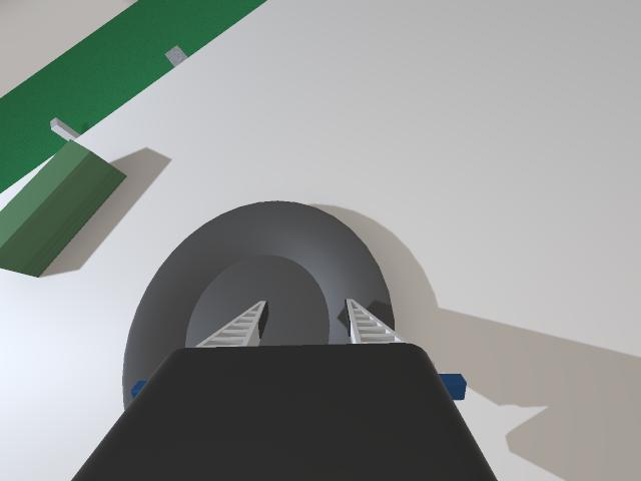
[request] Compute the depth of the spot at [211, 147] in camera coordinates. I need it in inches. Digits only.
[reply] 12.4
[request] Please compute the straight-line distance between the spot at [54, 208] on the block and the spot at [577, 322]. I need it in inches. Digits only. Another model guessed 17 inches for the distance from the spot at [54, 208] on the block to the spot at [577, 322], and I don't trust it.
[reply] 17.8
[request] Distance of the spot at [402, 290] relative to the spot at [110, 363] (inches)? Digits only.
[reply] 9.7
